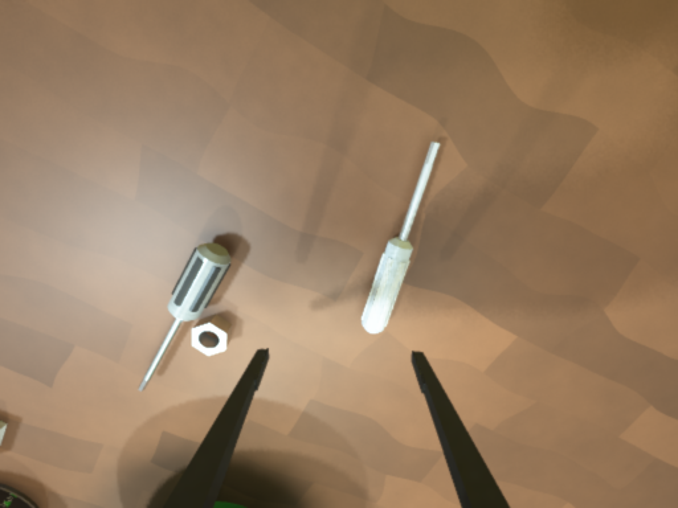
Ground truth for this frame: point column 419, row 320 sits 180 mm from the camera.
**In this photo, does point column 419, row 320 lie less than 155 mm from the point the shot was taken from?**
No

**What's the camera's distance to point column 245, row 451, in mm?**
215 mm

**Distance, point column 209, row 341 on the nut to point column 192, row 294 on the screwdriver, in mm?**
41 mm

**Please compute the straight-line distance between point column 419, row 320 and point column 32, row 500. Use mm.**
323 mm

